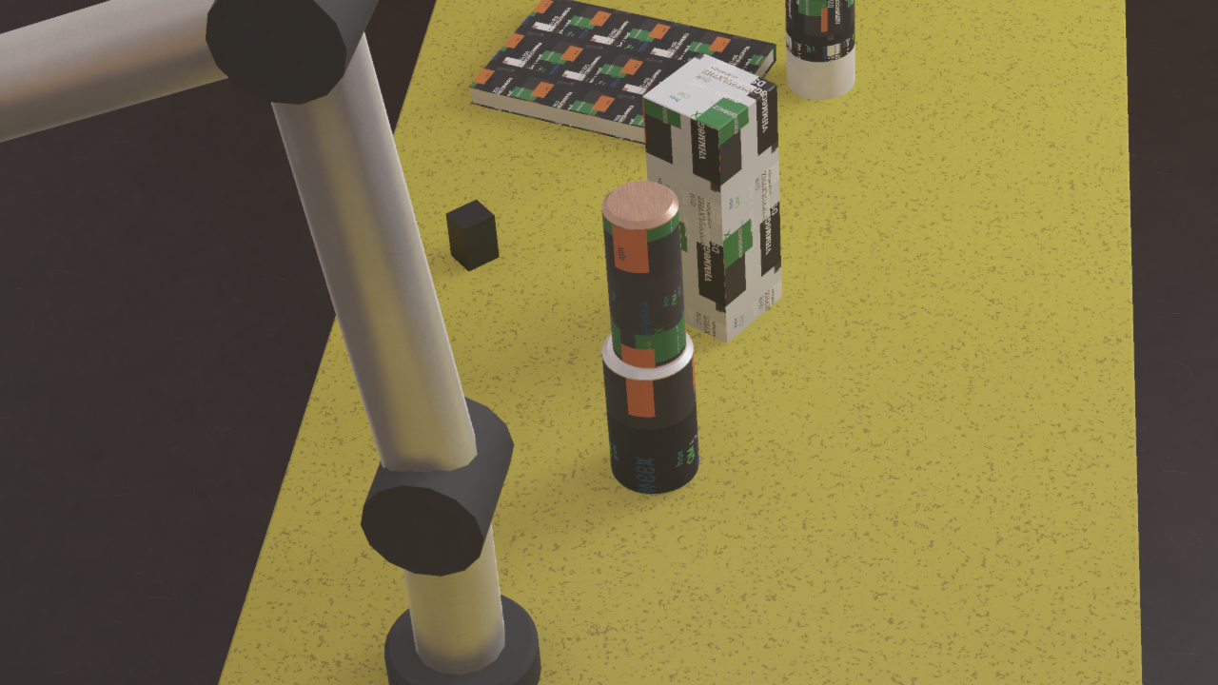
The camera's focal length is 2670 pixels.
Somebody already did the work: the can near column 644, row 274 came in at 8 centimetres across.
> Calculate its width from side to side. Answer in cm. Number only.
8
